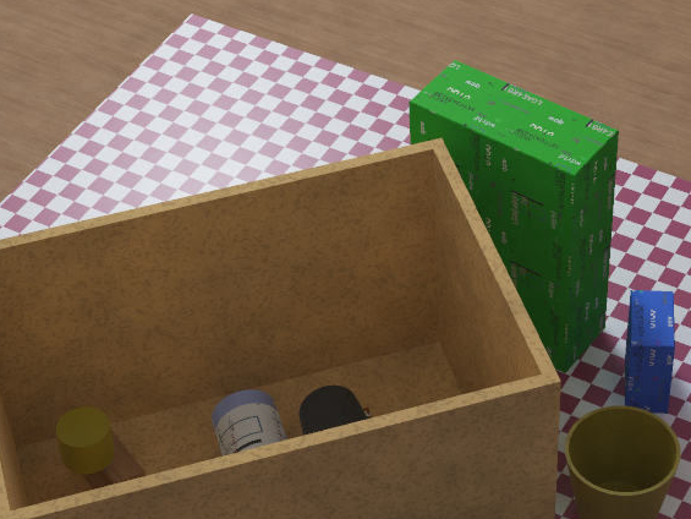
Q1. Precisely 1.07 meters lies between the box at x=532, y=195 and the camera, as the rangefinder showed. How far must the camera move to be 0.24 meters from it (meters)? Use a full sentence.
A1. That comes to 0.83 meters.

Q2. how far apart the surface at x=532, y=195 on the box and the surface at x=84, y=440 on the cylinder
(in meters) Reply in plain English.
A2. Straight-line distance, the surface at x=532, y=195 on the box to the surface at x=84, y=440 on the cylinder: 0.29 meters.

